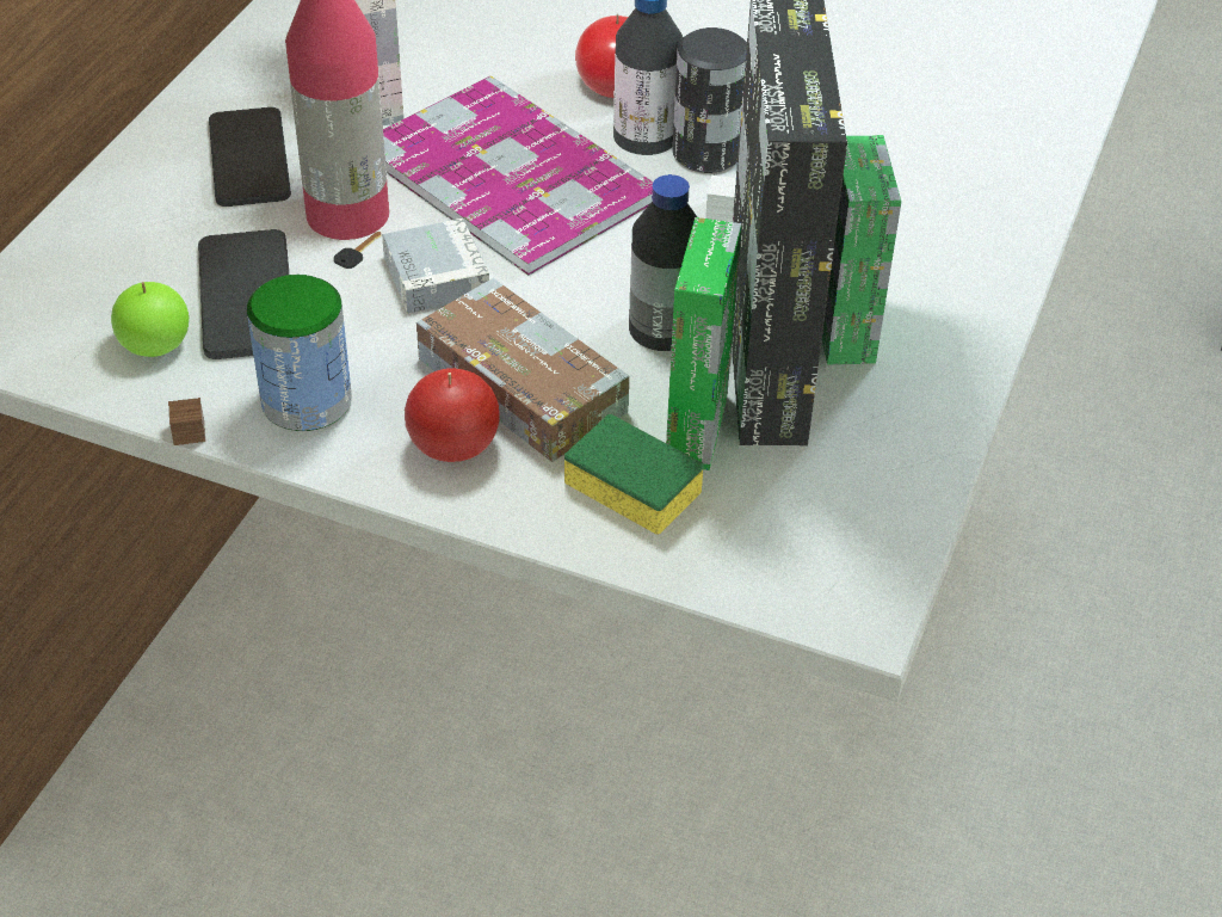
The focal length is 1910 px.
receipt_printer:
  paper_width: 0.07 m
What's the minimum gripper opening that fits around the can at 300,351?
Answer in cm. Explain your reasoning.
Distance from the camera: about 150.8 cm
Edge pixels: (254, 357), (346, 347)
Size in the image = sqrt((346 - 254)^2 + (357 - 347)^2) = 93 px
Actual size = distance from the camera * size in the image / focal length = 150.8 * 93 / 1910 = 7.3 cm
